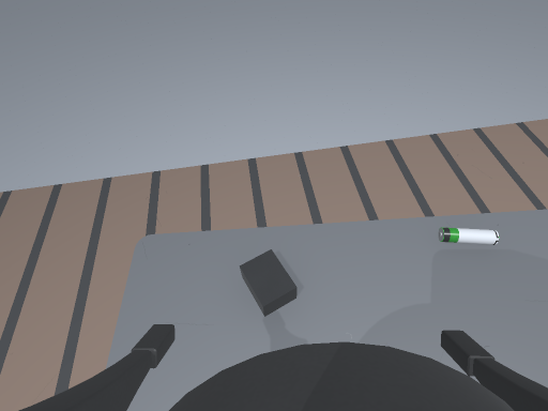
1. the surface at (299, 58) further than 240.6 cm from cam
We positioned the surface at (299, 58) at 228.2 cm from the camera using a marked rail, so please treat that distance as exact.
no
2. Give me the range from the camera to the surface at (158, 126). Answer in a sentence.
The z-distance from the camera to the surface at (158, 126) is 188.9 cm.
